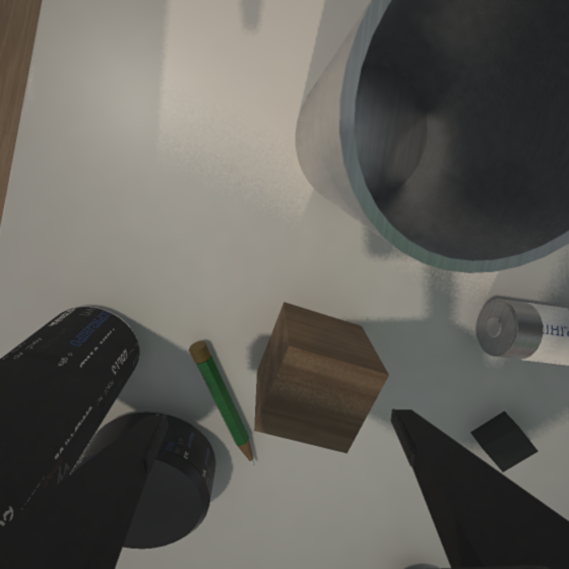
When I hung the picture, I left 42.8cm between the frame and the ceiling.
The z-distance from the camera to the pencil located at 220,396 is 21.2cm.
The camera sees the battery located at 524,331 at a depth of 18.1cm.
